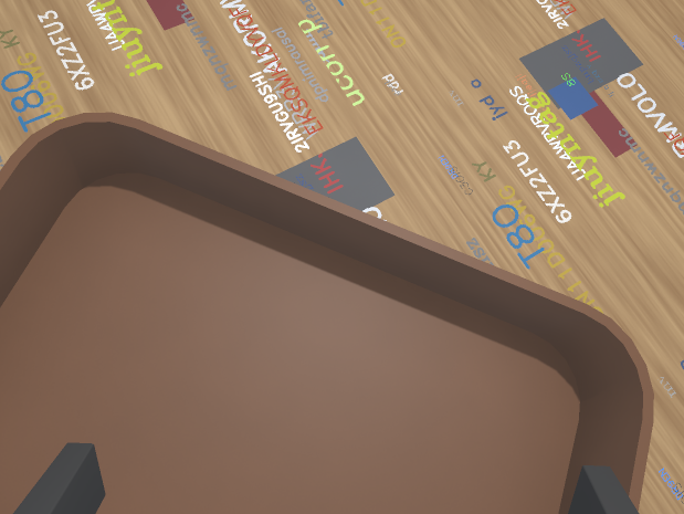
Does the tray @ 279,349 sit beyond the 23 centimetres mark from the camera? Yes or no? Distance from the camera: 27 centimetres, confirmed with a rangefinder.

Yes.

